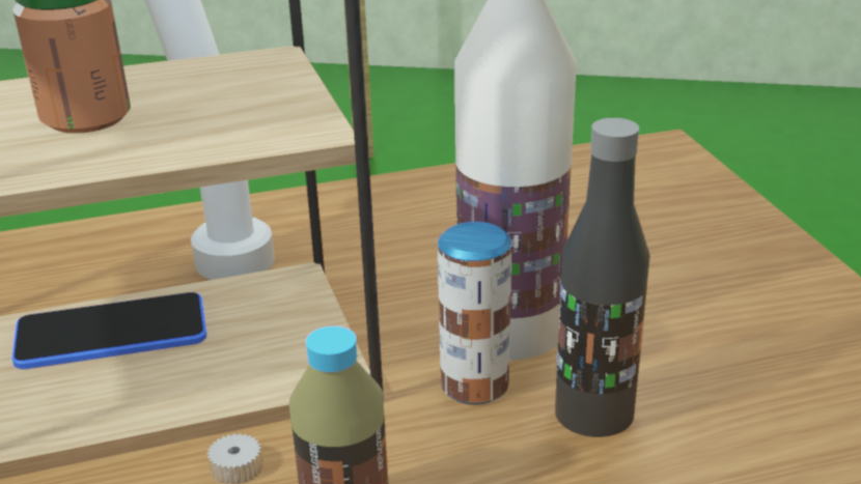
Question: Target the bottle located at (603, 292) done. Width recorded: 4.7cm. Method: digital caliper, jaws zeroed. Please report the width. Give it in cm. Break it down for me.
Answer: Physical span = 4.7 cm (your figure)
Answer: 4.7 cm
